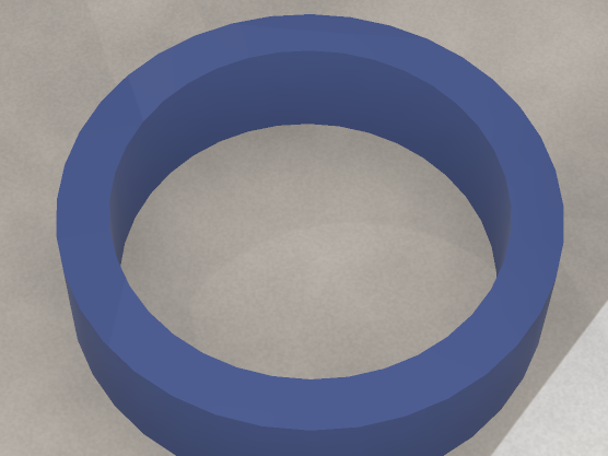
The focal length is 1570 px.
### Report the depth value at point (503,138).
~306 millimetres

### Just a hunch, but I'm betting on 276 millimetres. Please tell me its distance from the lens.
~306 millimetres

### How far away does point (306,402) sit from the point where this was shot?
~272 millimetres

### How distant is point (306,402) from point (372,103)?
~81 millimetres

